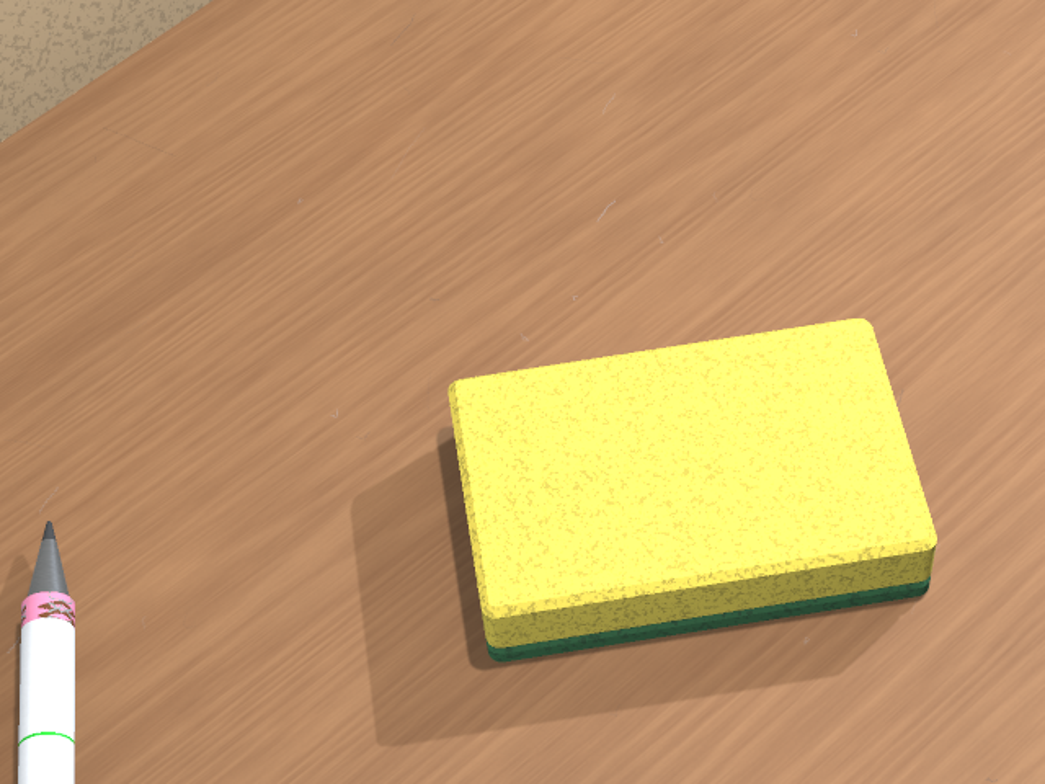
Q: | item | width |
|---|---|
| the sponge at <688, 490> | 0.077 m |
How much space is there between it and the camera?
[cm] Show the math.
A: Actual span = 7.7 cm (as stated)
Edge pixels: (674, 346), (717, 627)
Span in pixels = √((717 − 674)² + (627 − 346)²) = 284 px
Focal length ≈ 2150 px
Distance from the camera = focal length × actual span ÷ span in pixels = 2150 × 7.7 ÷ 284 = 58.3 cm
